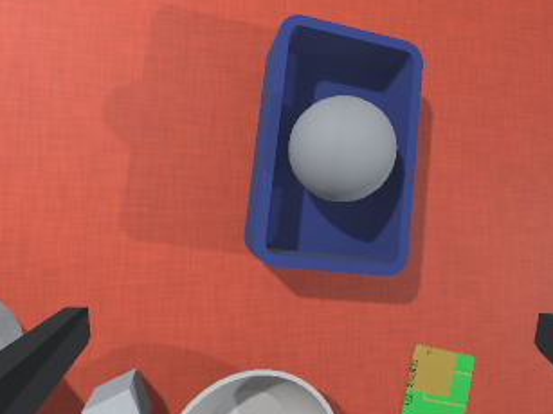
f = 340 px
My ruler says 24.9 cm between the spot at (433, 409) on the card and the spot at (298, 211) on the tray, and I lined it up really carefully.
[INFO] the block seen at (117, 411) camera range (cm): 26.8
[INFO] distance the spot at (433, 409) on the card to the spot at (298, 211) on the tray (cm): 24.9
